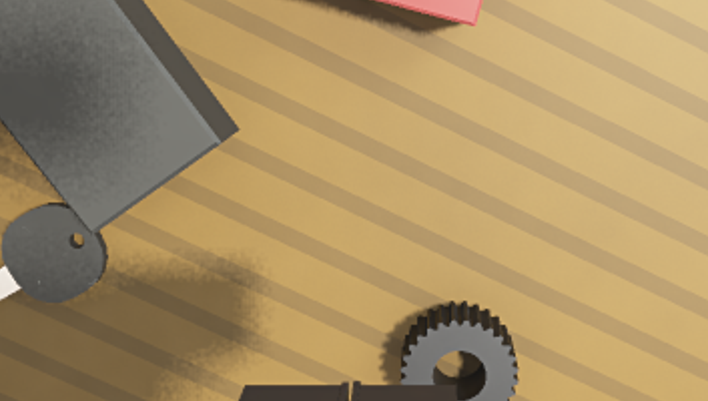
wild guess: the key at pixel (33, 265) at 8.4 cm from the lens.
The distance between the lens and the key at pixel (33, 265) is 24 cm.
